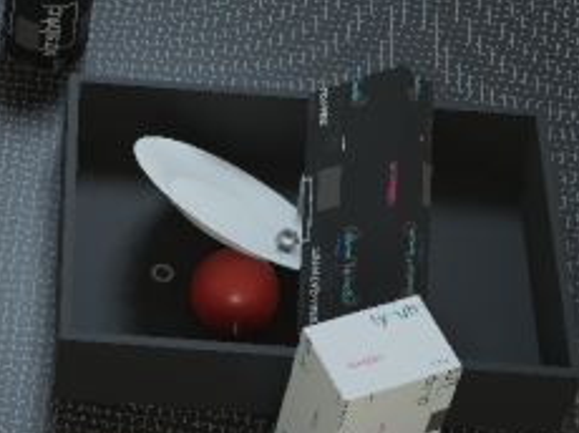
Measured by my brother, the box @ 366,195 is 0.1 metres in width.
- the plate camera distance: 1.9 metres
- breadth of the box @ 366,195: 0.1 metres
